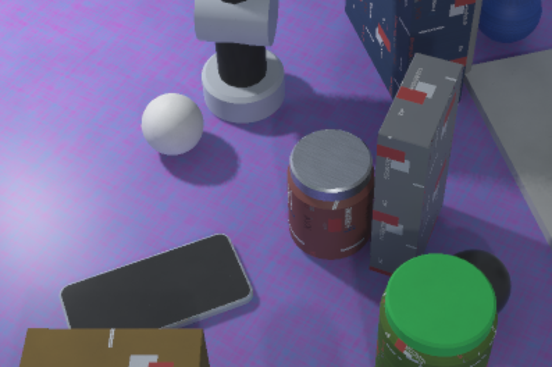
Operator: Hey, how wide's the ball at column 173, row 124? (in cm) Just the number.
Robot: 5.3
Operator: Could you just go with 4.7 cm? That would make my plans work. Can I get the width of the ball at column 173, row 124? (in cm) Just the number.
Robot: 5.3
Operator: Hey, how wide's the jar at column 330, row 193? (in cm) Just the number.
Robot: 6.7
